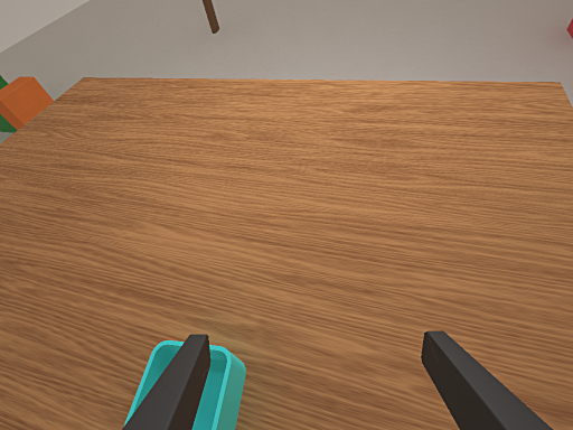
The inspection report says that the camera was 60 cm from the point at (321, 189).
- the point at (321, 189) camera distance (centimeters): 60
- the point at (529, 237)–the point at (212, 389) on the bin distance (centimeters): 54.4
